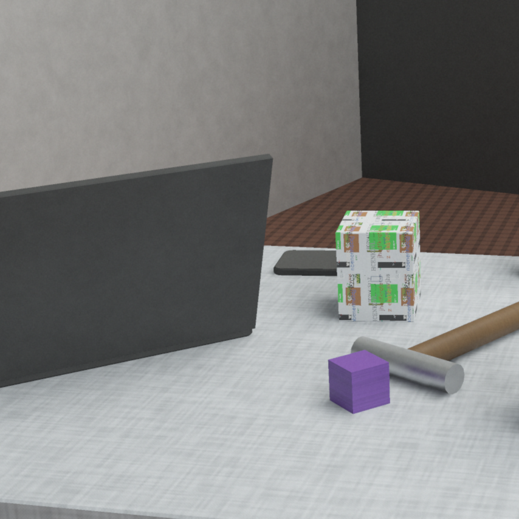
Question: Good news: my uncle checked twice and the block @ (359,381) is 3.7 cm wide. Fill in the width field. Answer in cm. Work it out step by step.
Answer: Physical size = 3.7 cm (as stated)
There's nothing to calculate: the width is 3.7 cm.
